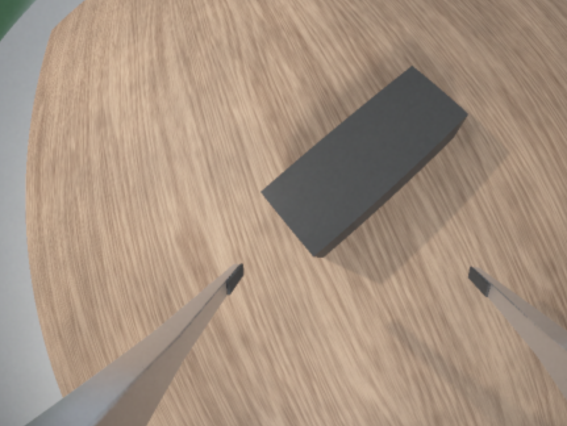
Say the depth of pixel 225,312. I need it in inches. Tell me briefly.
The camera is 7.4 in from pixel 225,312.

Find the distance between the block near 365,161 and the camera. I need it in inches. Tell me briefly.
It's roughly 5.7 in from the lens.

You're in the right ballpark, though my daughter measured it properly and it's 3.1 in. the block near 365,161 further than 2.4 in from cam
Yes

